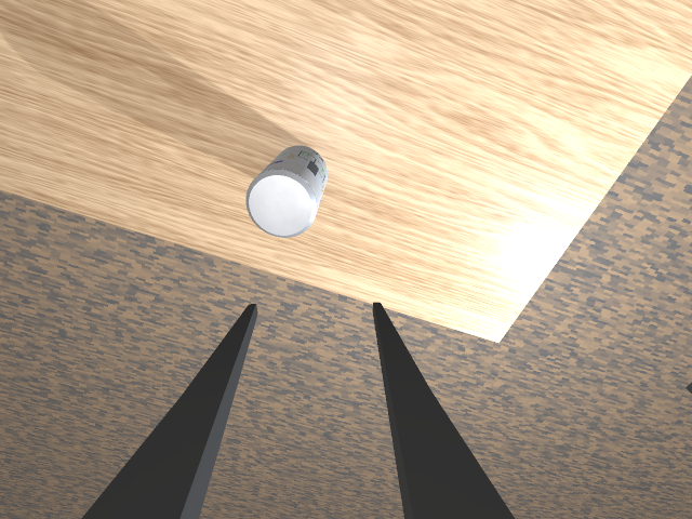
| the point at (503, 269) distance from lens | 48cm |
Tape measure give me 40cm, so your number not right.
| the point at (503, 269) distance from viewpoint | 40cm |
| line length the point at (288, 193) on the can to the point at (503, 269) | 27cm |
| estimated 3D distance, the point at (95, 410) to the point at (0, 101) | 138cm |
